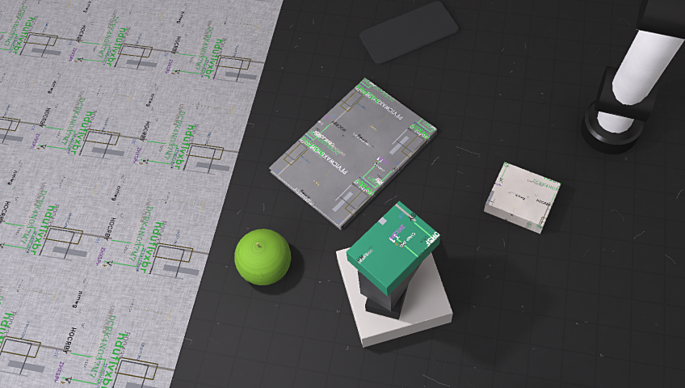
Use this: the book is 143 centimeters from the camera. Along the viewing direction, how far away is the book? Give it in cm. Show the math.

Depth = 143.0 cm (given)
So the depth is 143.0 cm.
